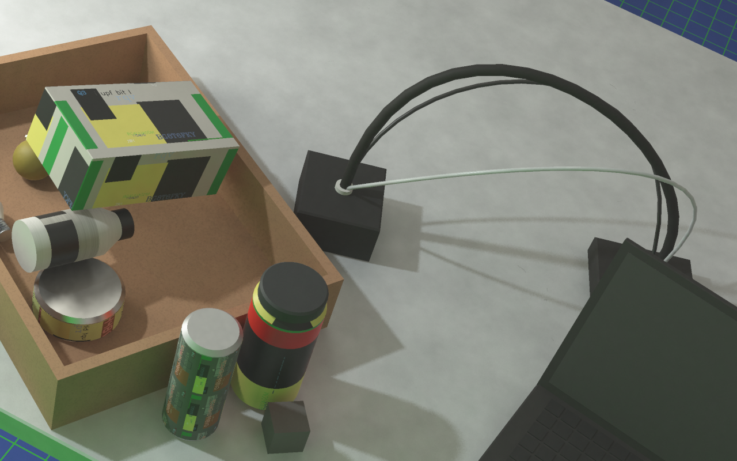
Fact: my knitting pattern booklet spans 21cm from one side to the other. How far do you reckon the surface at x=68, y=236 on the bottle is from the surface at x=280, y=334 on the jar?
Around 22.6cm
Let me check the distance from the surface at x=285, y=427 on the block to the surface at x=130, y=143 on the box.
Around 30.3cm
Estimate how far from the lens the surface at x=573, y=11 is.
Around 183.1cm
